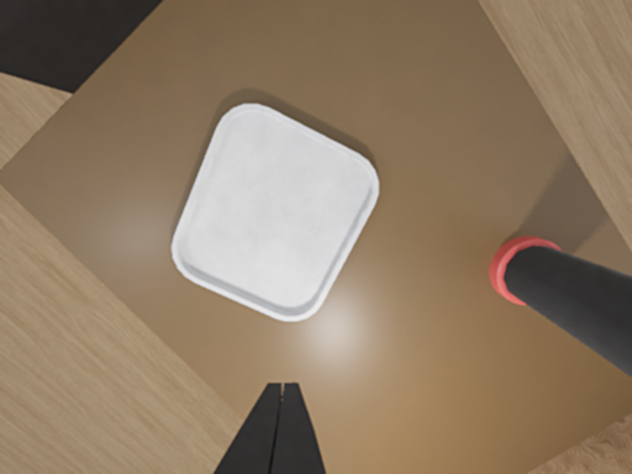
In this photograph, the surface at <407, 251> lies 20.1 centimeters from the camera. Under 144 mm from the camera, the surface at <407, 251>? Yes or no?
no
